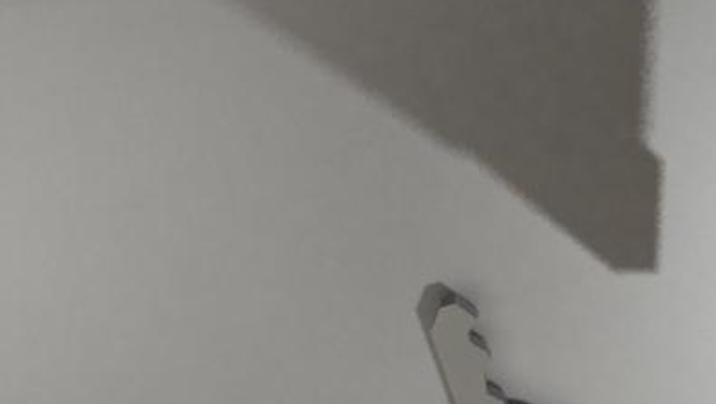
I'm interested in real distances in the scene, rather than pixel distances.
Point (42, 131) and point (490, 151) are 2 in apart.
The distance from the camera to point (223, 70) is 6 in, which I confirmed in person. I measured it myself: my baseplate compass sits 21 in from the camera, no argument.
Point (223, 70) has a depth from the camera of 6 in.
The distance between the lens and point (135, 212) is 6 in.
